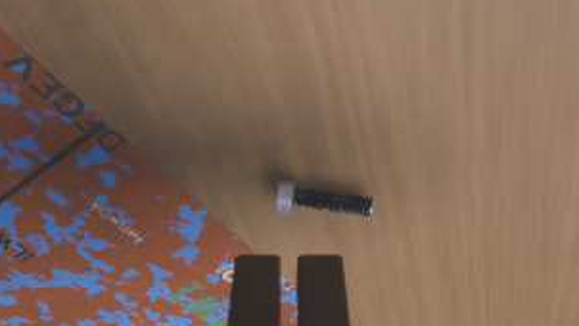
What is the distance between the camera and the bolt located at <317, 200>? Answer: Roughly 134 millimetres.
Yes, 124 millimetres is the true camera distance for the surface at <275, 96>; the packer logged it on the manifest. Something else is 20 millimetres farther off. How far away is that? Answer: 144 millimetres.
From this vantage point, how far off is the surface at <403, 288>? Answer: Roughly 168 millimetres.
